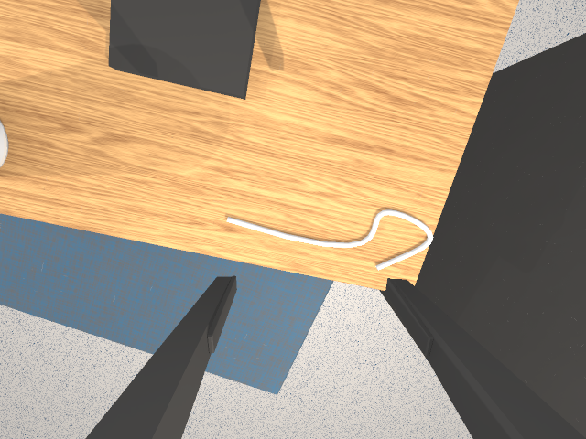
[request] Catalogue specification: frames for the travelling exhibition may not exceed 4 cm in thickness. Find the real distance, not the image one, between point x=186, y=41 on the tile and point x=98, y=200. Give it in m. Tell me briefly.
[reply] About 0.154 metres, straight-line.
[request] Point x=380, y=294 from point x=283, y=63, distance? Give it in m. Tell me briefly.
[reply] Around 1.088 metres, point to point.
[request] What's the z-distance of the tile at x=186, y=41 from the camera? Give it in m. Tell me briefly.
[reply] I'd estimate 0.185 metres.
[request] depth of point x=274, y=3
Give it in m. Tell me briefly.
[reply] Somewhere near 0.188 metres.
